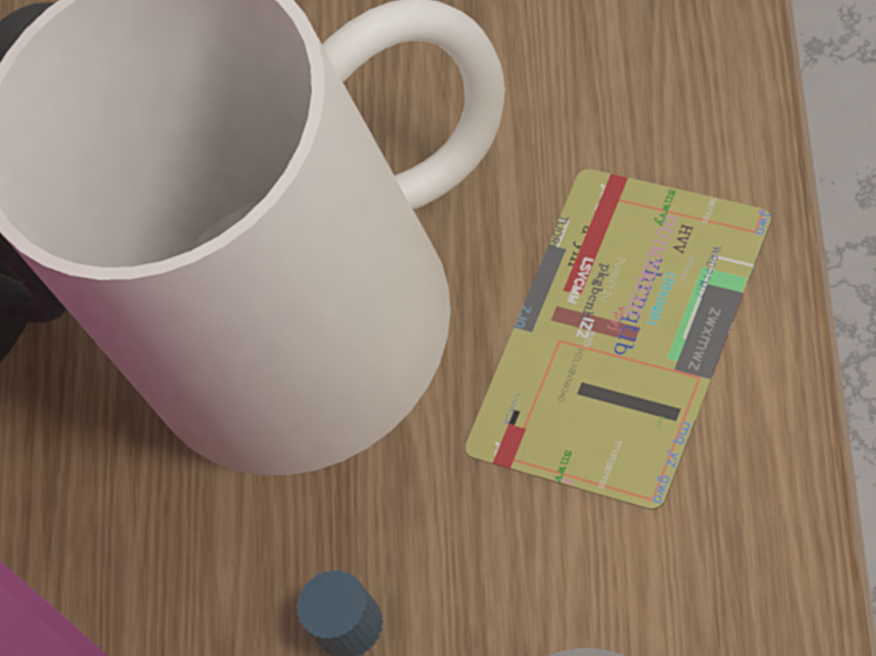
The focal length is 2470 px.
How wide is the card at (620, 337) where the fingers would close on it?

I'd estimate 5.4 cm.

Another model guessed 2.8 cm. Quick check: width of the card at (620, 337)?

Around 5.4 cm across.

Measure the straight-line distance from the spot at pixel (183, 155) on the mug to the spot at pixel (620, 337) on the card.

About 12.3 cm apart.

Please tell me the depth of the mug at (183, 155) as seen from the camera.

I'd estimate 64.7 cm.

